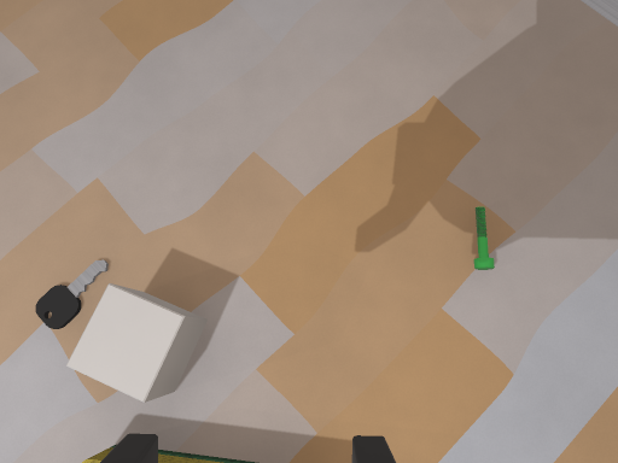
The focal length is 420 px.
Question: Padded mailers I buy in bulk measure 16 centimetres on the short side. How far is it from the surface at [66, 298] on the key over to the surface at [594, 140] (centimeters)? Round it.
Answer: I'd say 30 centimetres.

